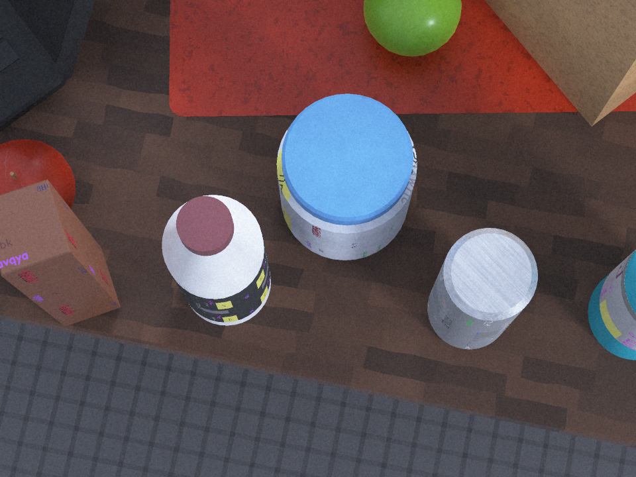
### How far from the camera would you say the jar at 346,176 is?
82.8 cm

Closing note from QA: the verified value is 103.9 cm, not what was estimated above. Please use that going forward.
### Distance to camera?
103.9 cm

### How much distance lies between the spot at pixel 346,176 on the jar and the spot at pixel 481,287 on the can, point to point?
13.2 cm

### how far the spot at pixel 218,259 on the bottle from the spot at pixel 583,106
37.3 cm

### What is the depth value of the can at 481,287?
99.2 cm

